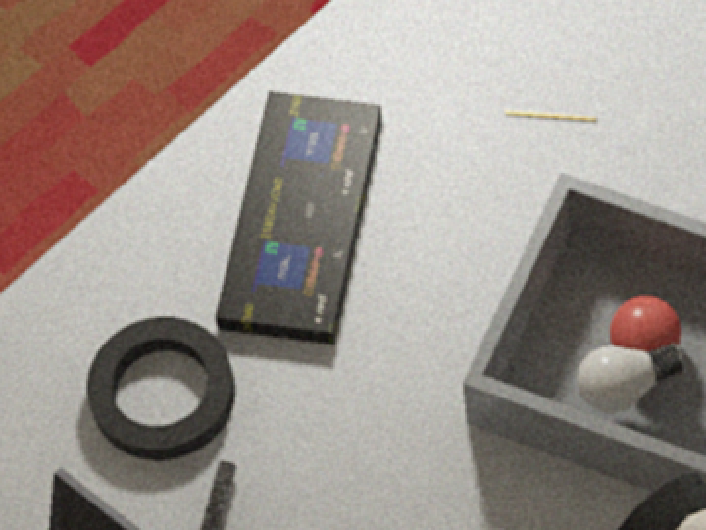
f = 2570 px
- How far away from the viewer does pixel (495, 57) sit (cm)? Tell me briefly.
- Pixel (495, 57) sits about 218 cm away.
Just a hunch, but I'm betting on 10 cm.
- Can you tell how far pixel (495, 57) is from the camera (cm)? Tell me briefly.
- I'd estimate 218 cm.
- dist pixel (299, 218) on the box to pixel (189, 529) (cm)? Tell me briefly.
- They're about 27 cm apart.
